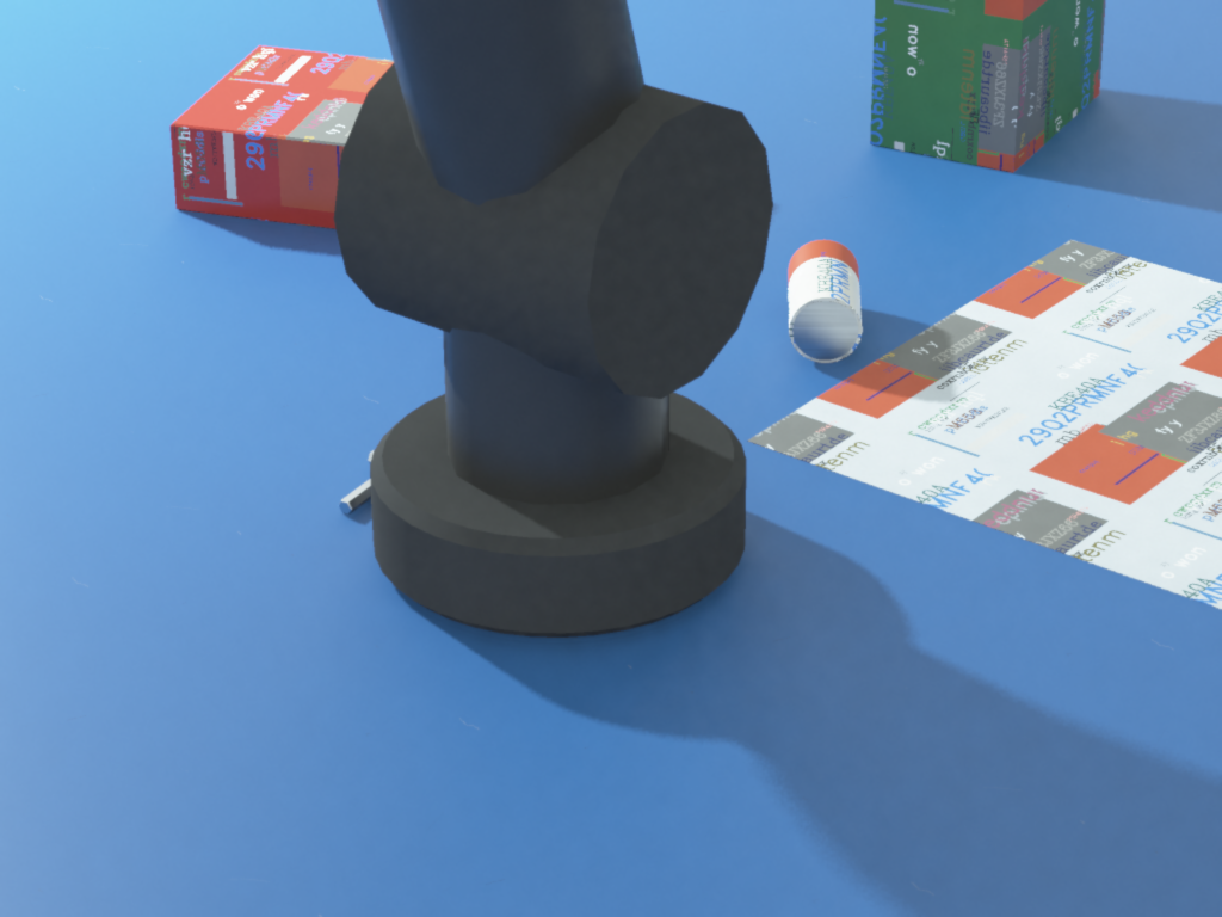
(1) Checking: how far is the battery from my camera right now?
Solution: 1169 mm
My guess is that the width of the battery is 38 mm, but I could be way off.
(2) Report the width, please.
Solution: 25 mm
